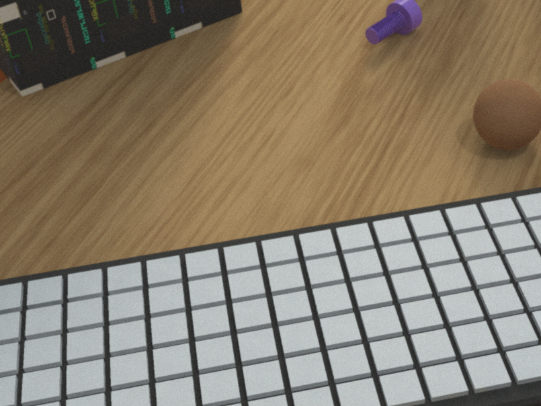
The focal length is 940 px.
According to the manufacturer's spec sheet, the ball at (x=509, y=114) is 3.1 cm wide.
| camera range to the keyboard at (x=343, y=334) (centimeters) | 33.8 |
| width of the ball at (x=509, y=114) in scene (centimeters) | 3.1 |
